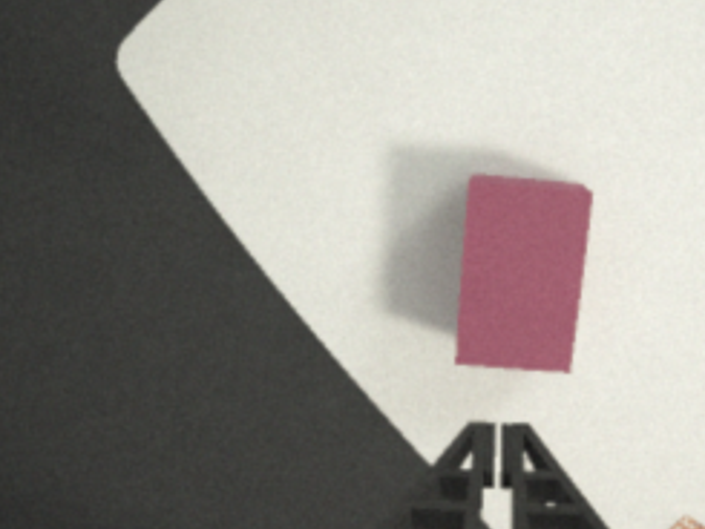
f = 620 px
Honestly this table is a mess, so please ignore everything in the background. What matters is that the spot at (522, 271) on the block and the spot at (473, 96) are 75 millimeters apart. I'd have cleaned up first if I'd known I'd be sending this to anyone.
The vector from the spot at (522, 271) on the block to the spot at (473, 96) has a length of 75 millimeters.
